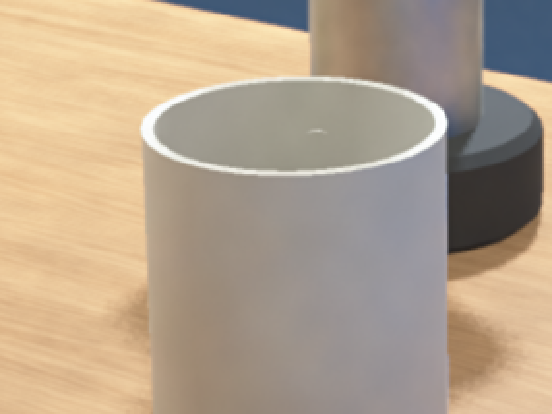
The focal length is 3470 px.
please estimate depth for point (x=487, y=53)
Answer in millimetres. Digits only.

4486

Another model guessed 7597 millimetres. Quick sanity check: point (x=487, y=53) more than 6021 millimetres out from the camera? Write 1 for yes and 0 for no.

0

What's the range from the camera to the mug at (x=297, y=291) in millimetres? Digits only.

962

